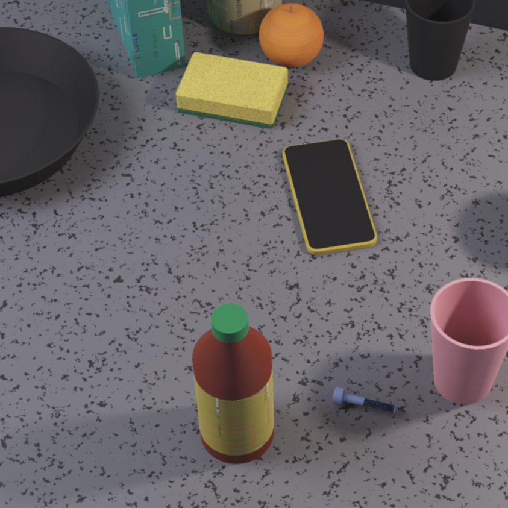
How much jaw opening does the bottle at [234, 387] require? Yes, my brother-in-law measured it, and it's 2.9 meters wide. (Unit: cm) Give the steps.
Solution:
2.9 meters can't be right, so I'll go by the picture.
Distance ≈ 108.8 cm
Endpoints: (195, 384), (272, 382)
Size in pixels = √((272 − 195)² + (384 − 382)²) = 77 px
Focal length ≈ 1310 px
True size = distance × size in pixels / focal length = 108.8 × 77 / 1310 = 6.4 cm
